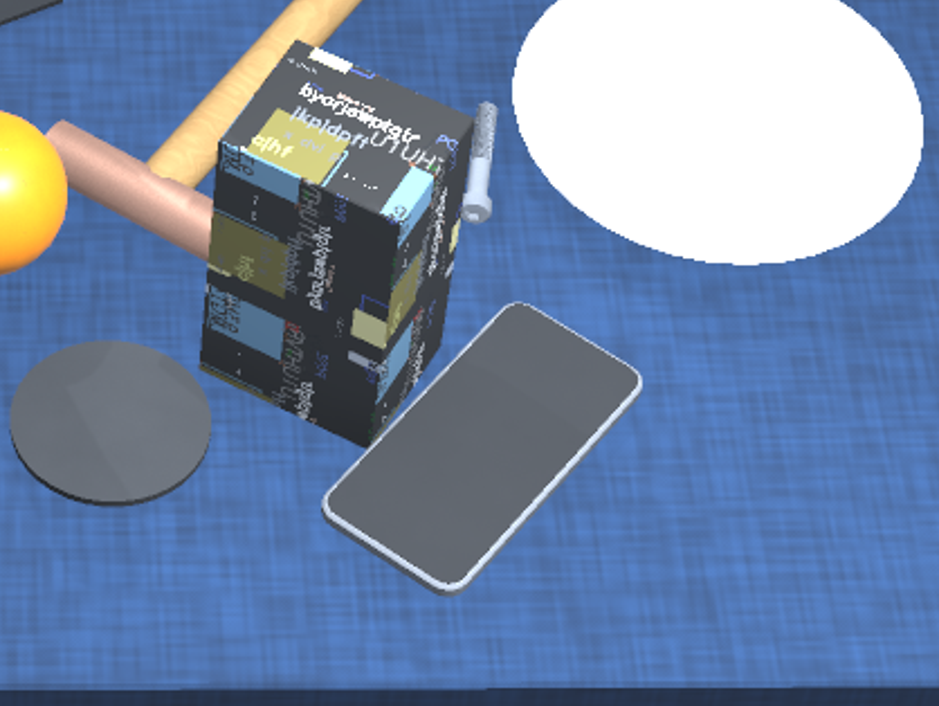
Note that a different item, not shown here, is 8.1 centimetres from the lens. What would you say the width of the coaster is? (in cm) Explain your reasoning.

Depth ≈ 180.6 cm
Opposite edges: (10, 423), (210, 423)
Apparent size = 210 − 10 = 200 px
Focal length ≈ 4090 px
Real size = depth × apparent size / focal length = 180.6 × 200 / 4090 = 8.8 cm
